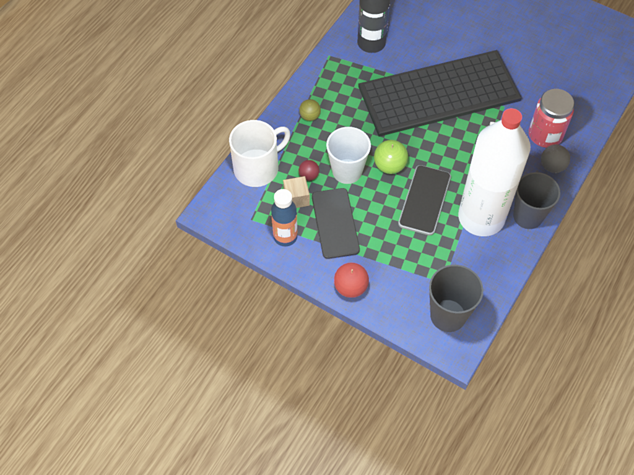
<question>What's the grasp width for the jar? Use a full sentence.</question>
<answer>Width-wise, the jar comes in at 0.07m.</answer>
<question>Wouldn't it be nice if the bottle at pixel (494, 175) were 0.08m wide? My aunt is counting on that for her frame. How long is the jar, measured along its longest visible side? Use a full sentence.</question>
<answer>The longest visible dimension of the jar is 0.12m.</answer>
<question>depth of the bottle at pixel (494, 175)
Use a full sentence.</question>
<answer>The depth at the bottle at pixel (494, 175) is 1.54m.</answer>
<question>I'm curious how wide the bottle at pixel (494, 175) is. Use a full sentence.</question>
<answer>The width of the bottle at pixel (494, 175) is 0.09m.</answer>
